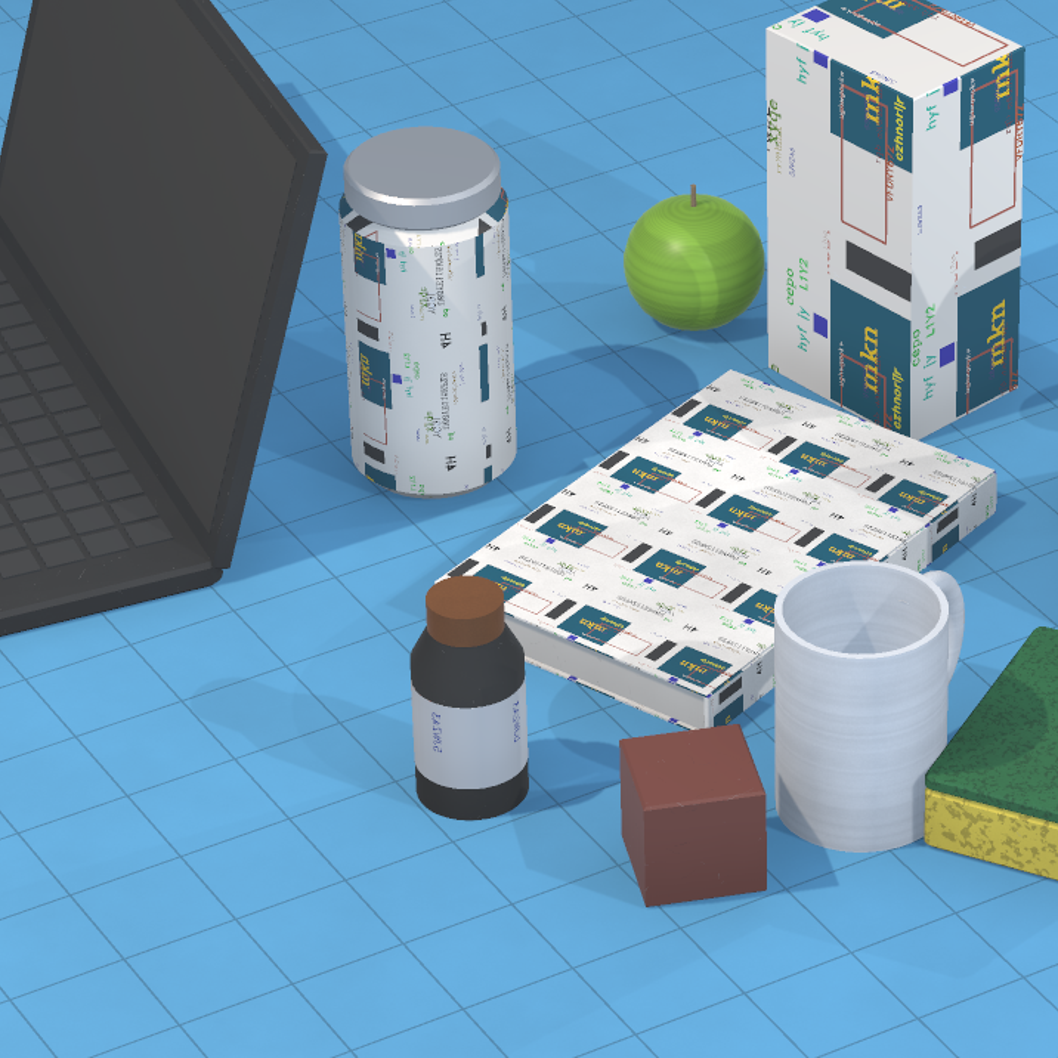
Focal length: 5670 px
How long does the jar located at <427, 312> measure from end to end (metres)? My estimate is 0.16m.
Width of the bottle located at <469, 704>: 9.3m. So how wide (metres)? About 0.04m, going by the photo. Is 9.3m a typo?
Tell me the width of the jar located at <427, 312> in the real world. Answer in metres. Probably around 0.07m.
